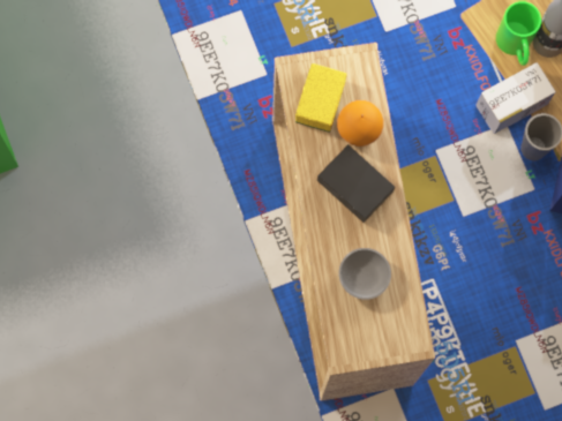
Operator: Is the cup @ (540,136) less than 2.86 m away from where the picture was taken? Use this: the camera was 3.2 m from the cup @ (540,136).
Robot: no
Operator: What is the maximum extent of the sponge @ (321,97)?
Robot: 0.11 m
